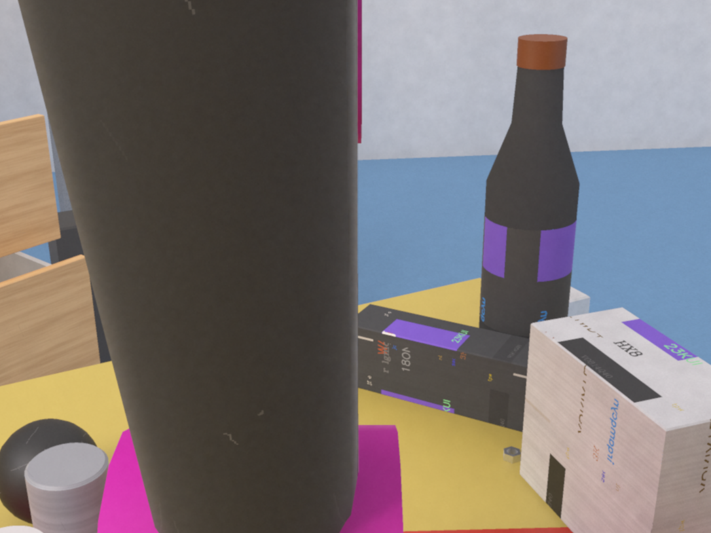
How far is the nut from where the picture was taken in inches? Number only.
21.7

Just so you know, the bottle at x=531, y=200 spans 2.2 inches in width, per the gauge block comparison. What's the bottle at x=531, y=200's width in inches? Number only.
2.2

